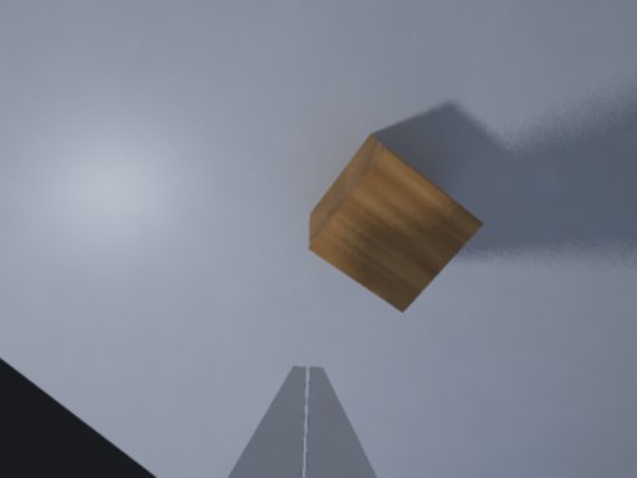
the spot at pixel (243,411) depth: 0.23 metres
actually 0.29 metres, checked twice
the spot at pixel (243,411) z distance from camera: 0.29 metres
